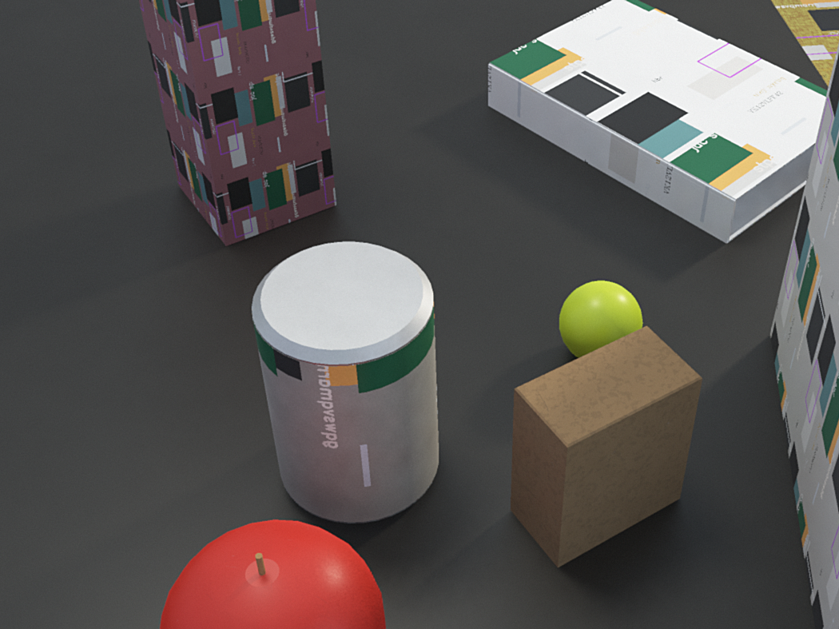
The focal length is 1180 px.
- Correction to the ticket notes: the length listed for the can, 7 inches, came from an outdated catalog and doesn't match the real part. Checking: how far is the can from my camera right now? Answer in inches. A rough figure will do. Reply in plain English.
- 18 inches, roughly.
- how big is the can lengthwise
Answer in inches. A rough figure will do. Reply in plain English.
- I'd say 5 inches.
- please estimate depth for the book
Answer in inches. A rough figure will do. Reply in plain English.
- Looks like 29 inches.
